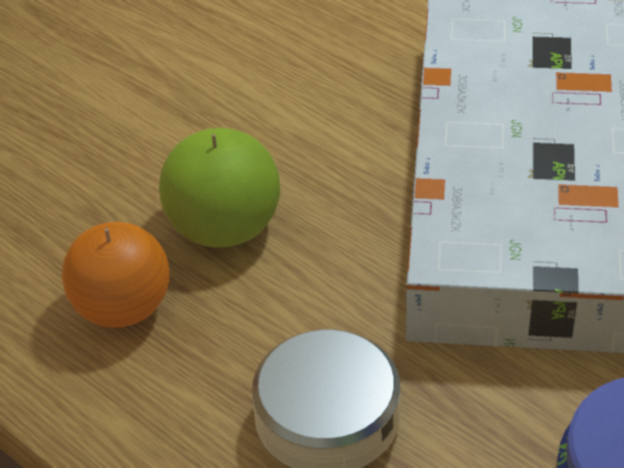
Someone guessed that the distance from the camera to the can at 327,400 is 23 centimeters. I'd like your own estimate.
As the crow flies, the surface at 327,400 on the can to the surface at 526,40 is 32 centimeters.
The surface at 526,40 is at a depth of 100 centimeters.
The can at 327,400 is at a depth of 82.2 centimeters.
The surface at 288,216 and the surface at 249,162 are 7.1 centimeters apart.
